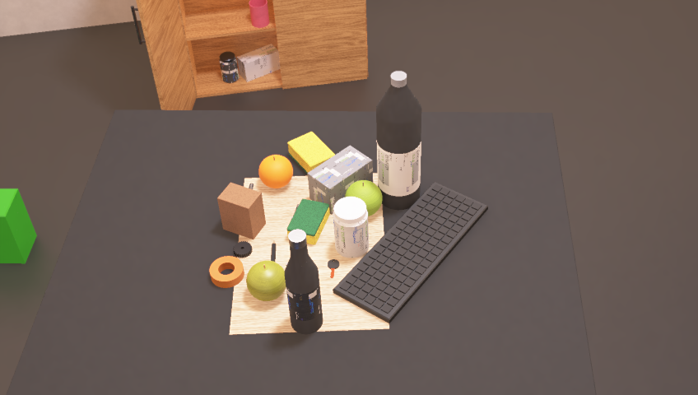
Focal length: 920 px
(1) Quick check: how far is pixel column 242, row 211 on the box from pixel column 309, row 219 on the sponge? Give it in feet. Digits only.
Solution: 0.5
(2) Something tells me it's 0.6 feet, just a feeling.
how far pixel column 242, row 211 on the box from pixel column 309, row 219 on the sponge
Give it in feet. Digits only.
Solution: 0.5
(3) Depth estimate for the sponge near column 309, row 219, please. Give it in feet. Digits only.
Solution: 6.1
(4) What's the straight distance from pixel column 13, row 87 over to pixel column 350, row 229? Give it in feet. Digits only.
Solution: 8.4
